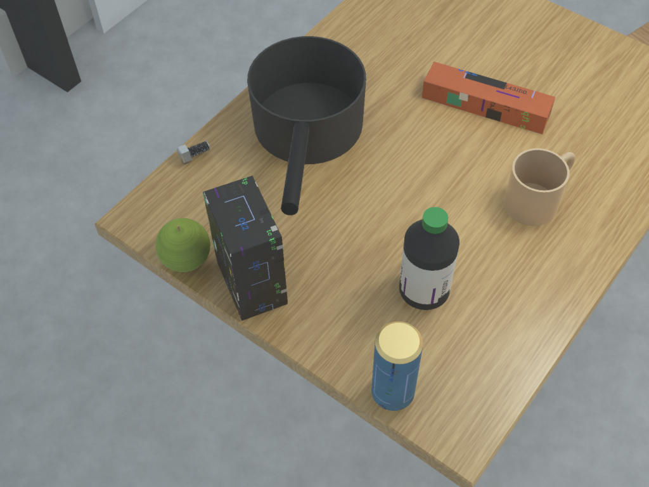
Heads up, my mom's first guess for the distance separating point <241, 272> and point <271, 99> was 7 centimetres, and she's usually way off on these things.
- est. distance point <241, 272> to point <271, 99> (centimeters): 40
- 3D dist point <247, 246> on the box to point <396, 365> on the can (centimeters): 22
